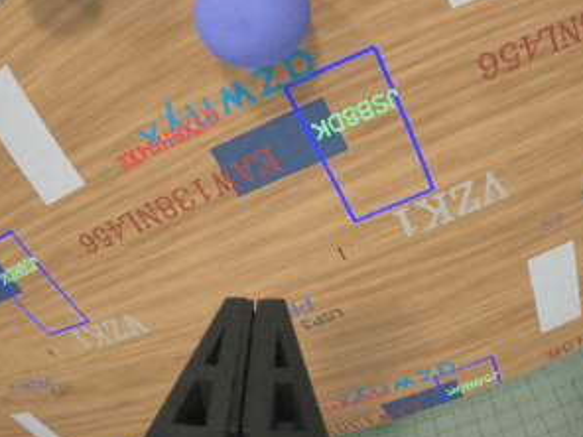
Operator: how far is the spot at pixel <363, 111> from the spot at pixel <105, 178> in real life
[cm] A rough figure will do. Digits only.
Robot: 13
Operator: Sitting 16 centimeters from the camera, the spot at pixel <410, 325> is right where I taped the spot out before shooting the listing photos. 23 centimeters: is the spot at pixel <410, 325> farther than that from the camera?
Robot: no
